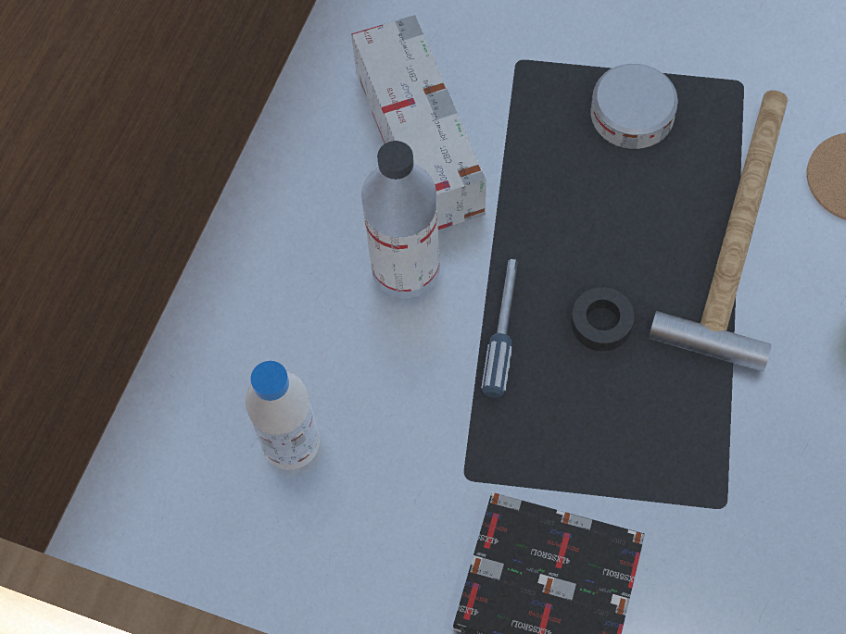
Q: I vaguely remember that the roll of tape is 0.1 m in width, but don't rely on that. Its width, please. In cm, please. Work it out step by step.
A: Depth ≈ 133.0 cm
Edges: (572, 314), (632, 324)
Apparent span = √((632 - 572)² + (324 - 314)²) = 61 px
Focal length ≈ 1420 px
Actual span = depth × apparent span / focal length = 133.0 × 61 / 1420 = 5.7 cm
